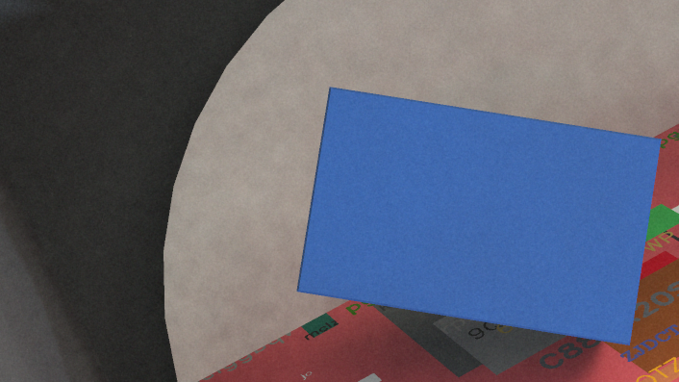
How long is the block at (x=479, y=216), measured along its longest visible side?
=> 3.1 inches
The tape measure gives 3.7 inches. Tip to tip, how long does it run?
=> 3.7 inches
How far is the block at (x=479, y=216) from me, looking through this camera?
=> 20.4 inches
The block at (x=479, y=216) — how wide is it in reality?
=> 2.3 inches
